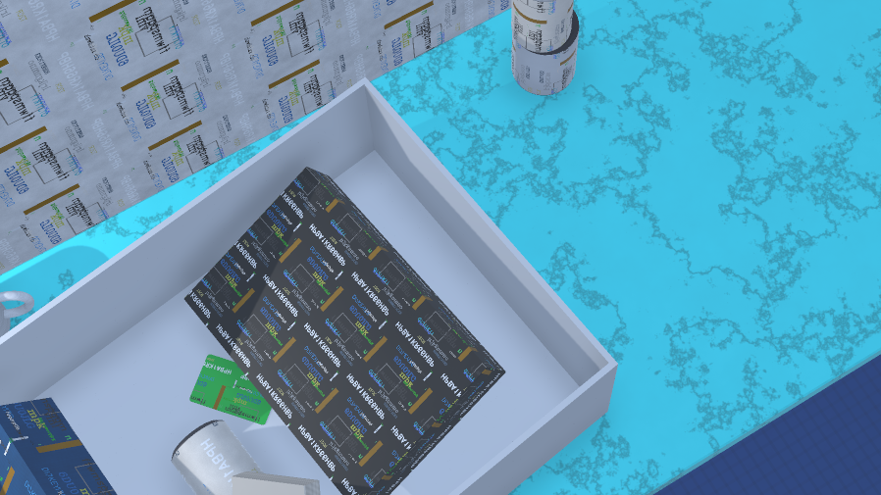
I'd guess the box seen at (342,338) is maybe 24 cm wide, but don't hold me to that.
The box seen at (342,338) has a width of 20 cm.
